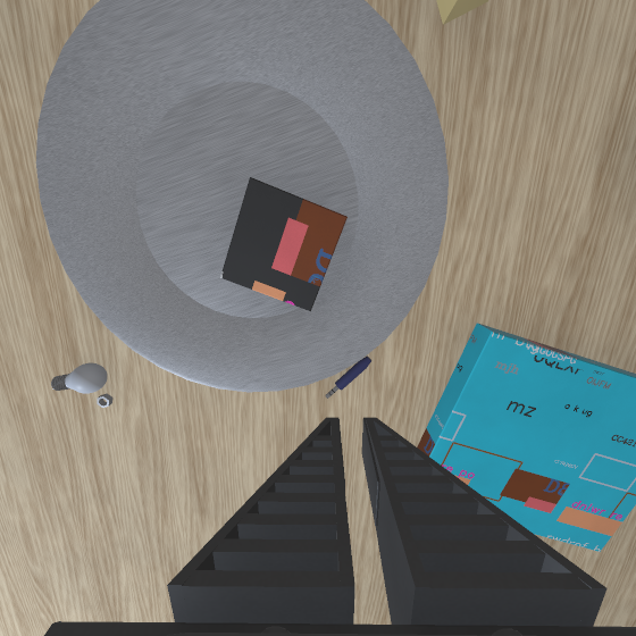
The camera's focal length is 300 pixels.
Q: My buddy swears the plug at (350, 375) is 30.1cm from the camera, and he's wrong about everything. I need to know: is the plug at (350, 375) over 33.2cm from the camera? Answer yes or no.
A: No.
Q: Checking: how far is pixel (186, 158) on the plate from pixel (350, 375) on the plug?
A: ~19.1cm.
